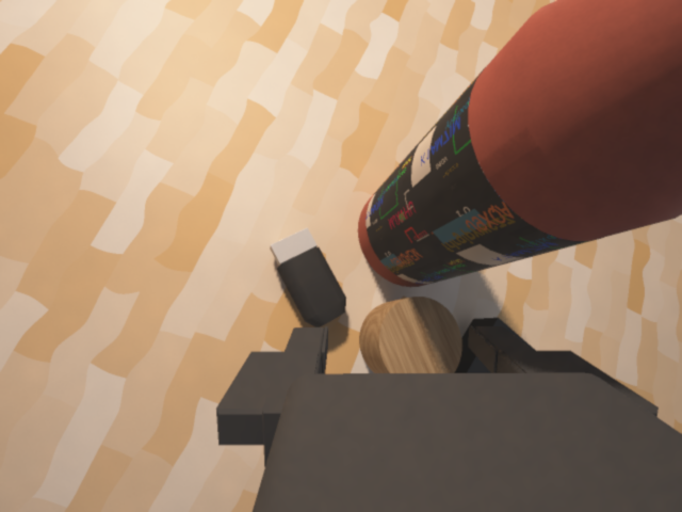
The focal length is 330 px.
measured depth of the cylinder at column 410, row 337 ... 0.153 meters
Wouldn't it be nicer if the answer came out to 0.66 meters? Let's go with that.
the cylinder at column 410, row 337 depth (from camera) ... 0.153 meters
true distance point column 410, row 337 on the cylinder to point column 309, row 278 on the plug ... 0.055 meters
